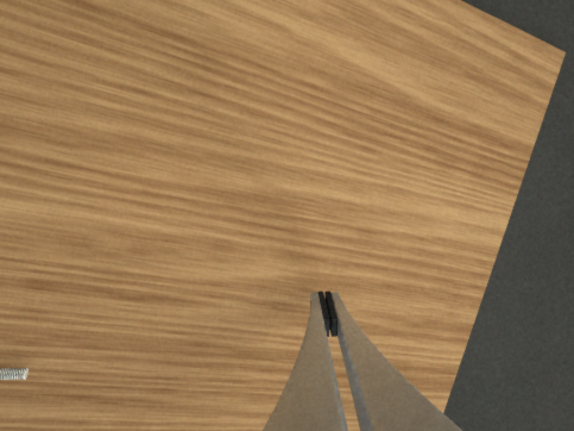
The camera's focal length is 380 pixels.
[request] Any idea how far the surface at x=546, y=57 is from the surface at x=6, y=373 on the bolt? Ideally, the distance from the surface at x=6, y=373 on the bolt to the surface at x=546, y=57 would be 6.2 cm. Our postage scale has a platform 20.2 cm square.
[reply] I get 19.3 cm.
